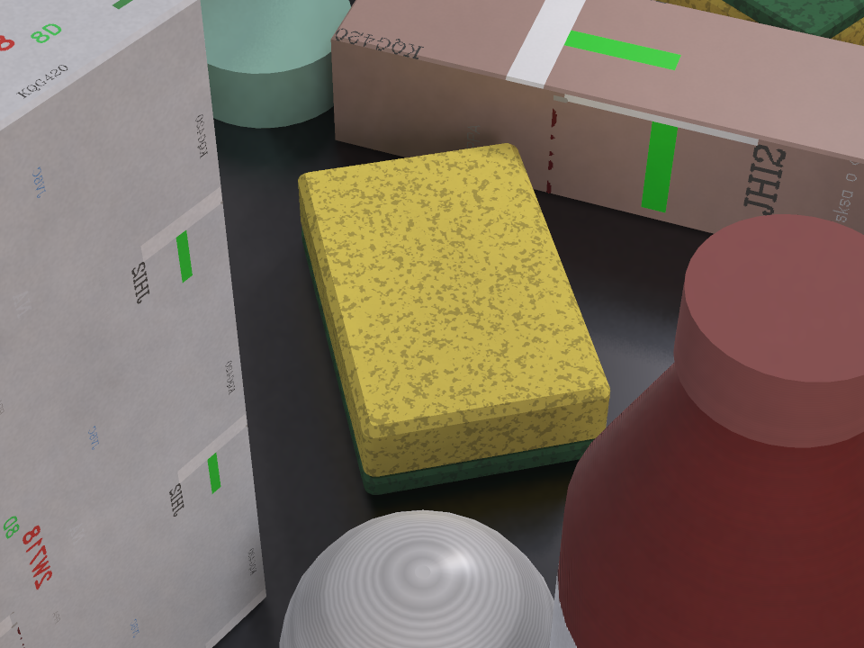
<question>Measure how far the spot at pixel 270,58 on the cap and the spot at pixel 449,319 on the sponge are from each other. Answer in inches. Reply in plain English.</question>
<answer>It comes to 4.4 inches.</answer>
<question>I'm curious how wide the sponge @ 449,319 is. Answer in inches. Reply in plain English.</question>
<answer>Probably around 2.4 inches.</answer>
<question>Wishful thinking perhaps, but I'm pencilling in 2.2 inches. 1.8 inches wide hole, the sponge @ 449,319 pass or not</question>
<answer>No</answer>
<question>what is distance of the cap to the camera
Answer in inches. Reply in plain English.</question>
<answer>Roughly 19.3 inches from the viewpoint.</answer>
